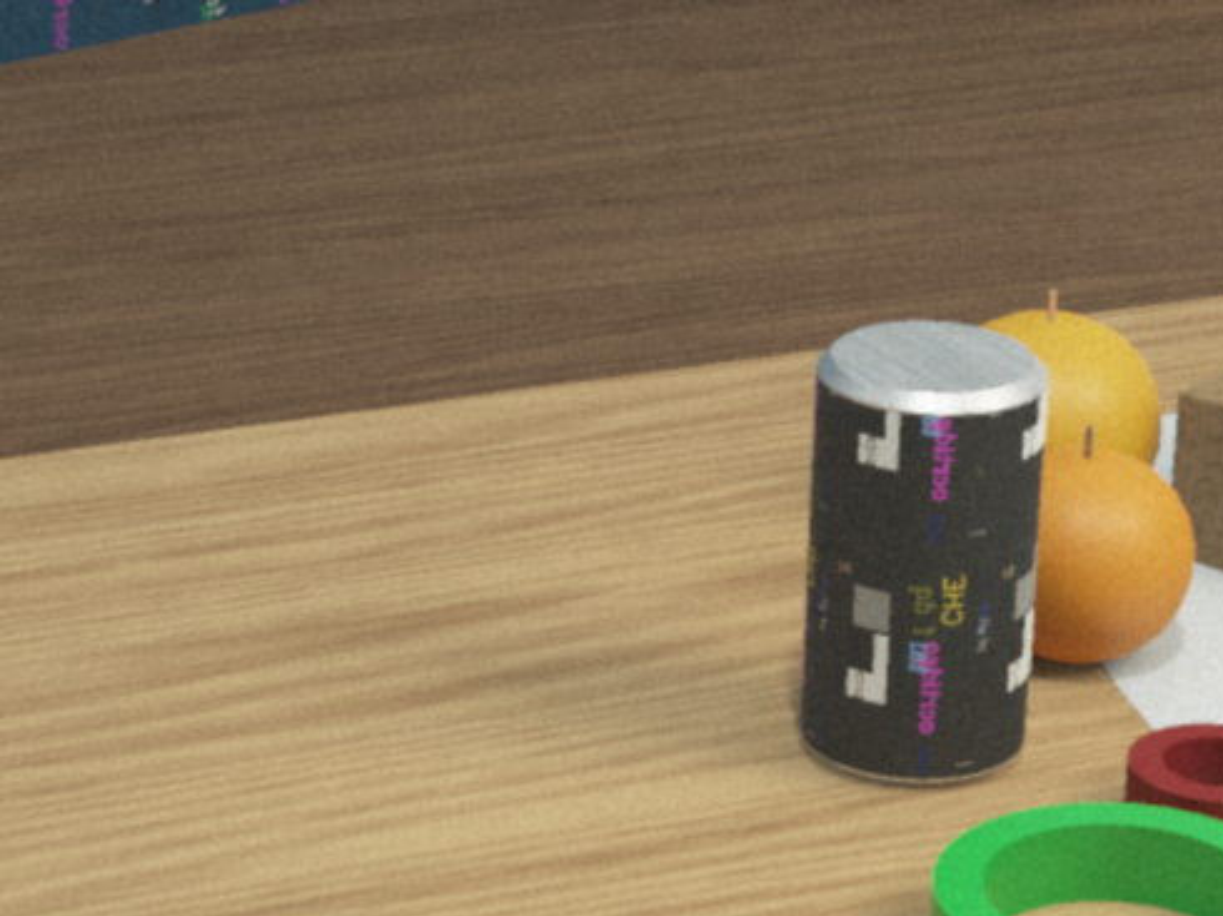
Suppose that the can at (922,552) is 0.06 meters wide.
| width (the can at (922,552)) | 0.06 meters |
